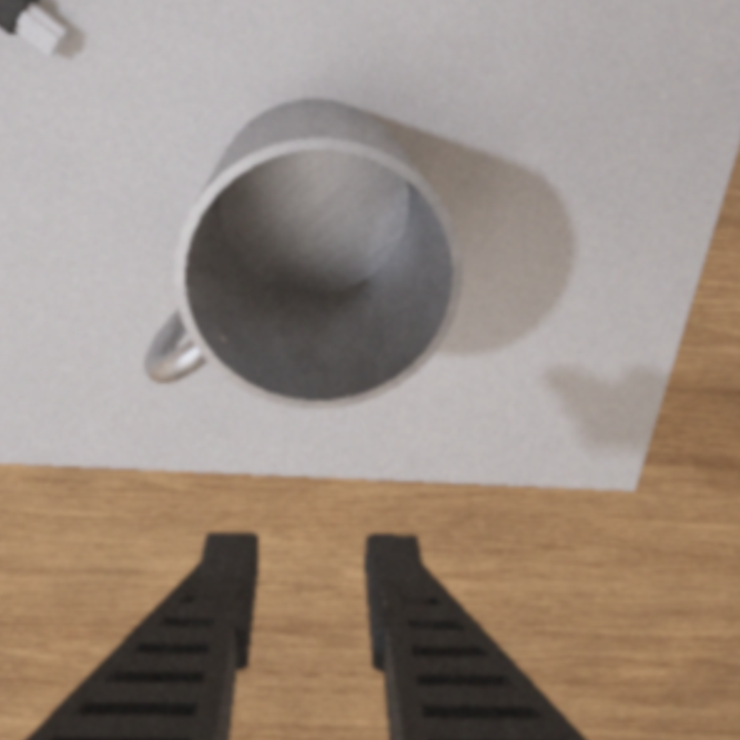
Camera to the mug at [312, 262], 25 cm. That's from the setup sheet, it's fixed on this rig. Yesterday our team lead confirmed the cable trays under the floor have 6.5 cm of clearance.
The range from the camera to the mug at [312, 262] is 25 cm.
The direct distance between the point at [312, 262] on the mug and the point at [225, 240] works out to 3.2 cm.
